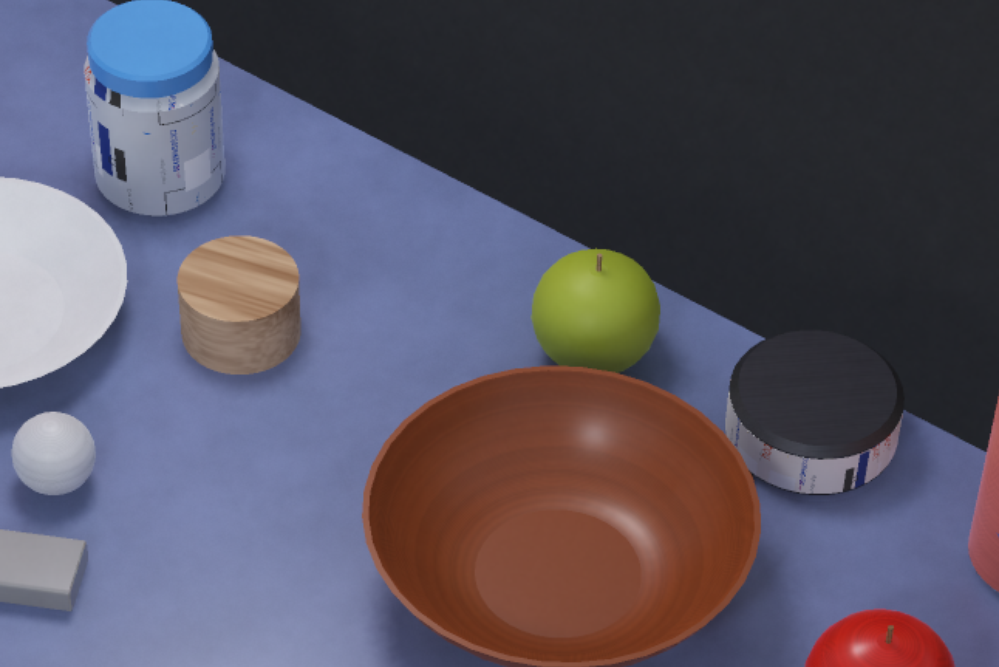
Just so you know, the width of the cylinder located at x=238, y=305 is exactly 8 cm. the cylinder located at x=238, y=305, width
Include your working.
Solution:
True span ~ 8.0 cm (as stated)
So the width is 8.0 cm.
